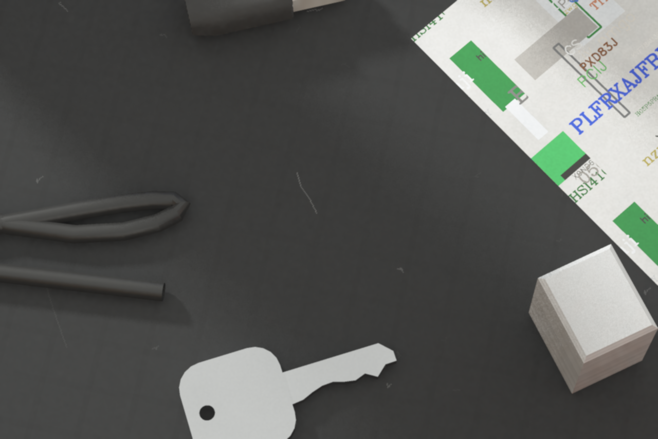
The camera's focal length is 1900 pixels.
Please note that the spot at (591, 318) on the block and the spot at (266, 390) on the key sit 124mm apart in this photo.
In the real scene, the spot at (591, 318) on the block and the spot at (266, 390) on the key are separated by 124mm, point to point.
